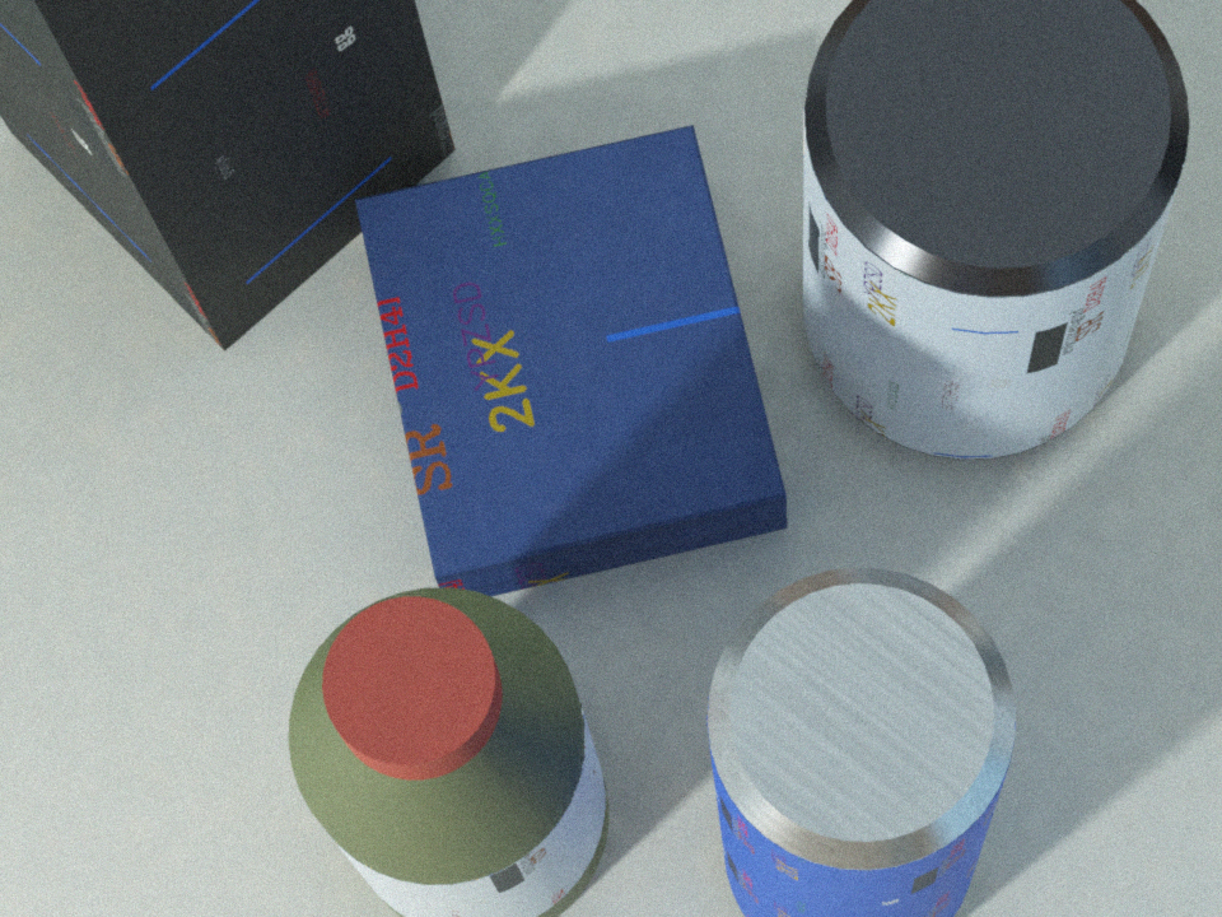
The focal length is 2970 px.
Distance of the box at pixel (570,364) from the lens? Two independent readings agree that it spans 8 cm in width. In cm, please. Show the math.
True size ~ 8.0 cm (your figure)
Opposite edges: (398, 403), (744, 326)
Size in pixels = sqrt((744 - 398)**2 + (403 - 326)**2) = 354 px
Depth = focal length * true size / size in pixels = 2970 * 8.0 / 354 = 67.1 cm
